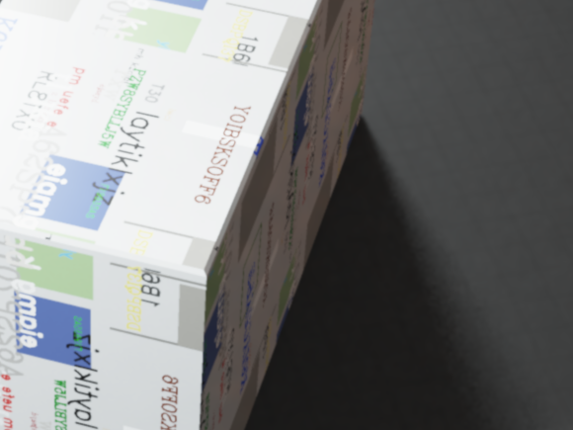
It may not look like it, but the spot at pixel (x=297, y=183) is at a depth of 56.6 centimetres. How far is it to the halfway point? 28.3 centimetres.
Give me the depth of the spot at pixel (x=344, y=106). 62.3 centimetres.
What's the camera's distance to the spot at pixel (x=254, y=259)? 52.3 centimetres.
